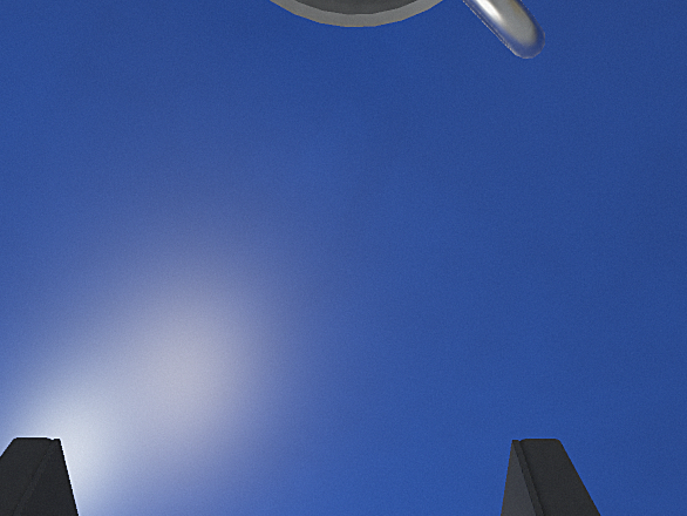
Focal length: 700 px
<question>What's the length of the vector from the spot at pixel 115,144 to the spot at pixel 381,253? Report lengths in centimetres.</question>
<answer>12 cm</answer>
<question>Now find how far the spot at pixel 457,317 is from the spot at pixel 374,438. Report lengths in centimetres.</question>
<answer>8 cm</answer>
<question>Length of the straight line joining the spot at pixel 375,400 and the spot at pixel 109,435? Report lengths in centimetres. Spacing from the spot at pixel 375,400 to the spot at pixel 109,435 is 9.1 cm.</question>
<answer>9.1 cm</answer>
